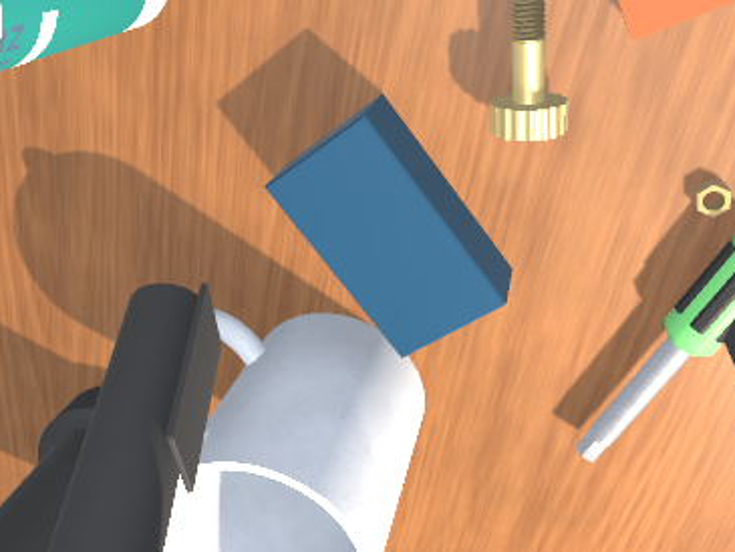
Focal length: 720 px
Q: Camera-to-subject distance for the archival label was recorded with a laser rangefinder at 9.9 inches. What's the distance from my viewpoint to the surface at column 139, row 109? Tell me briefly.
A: 10.6 inches, roughly.
